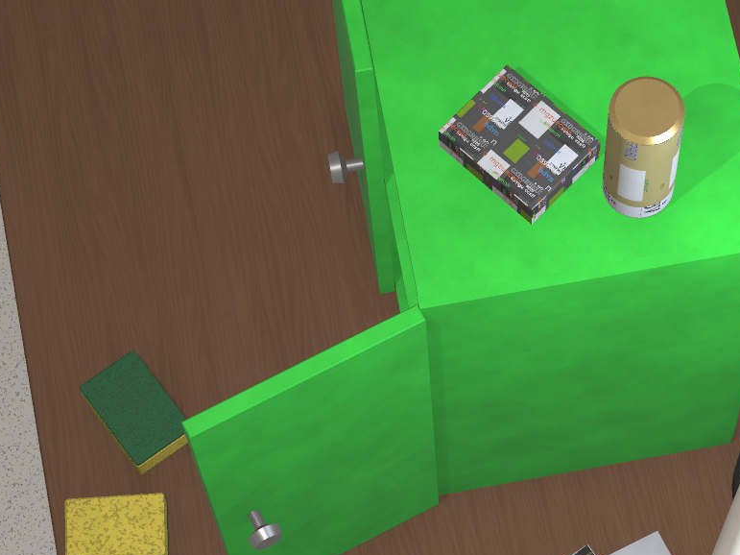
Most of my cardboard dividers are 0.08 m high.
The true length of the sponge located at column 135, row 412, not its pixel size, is 0.1 m.
